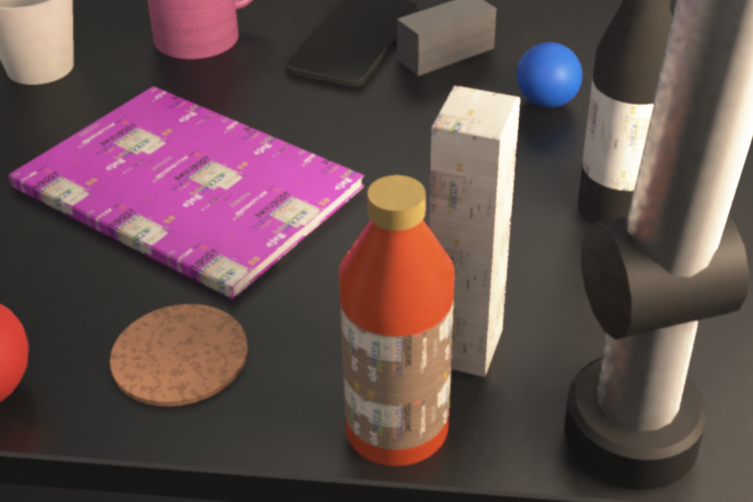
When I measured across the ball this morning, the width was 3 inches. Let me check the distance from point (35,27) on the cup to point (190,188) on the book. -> The vector from point (35,27) on the cup to point (190,188) on the book has a length of 12.2 inches.
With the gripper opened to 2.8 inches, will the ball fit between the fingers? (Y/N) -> N
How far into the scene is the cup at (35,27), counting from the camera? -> The distance from the camera to the cup at (35,27) is 51.3 inches.
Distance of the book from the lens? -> Relative to the camera, the book sits at a depth of 46.3 inches.
